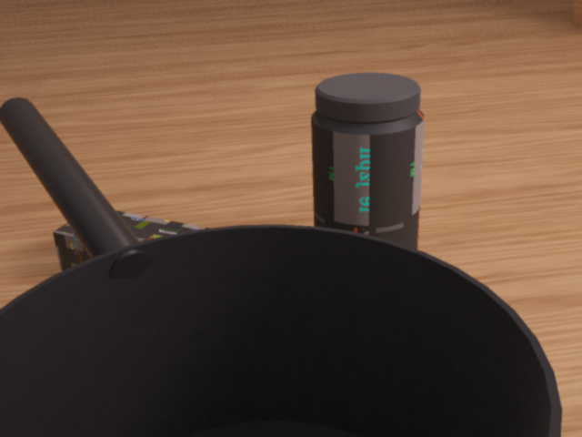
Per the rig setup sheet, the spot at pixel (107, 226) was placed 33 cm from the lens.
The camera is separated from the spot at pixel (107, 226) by 33 cm.
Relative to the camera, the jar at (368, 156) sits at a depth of 43.2 cm.
